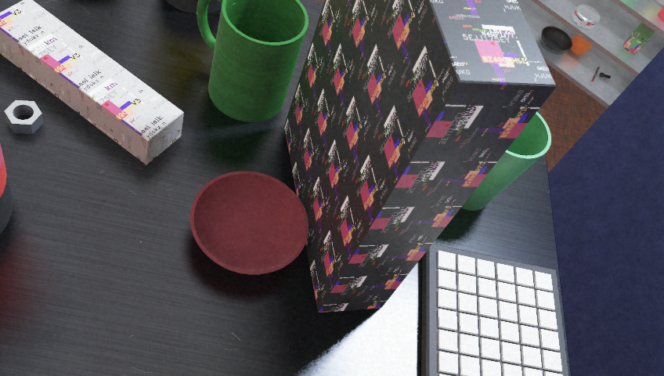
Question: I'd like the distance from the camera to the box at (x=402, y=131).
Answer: 392mm

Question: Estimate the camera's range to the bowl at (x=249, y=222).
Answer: 583mm

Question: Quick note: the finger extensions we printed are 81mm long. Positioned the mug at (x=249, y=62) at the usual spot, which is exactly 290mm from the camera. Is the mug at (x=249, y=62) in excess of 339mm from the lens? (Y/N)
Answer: N

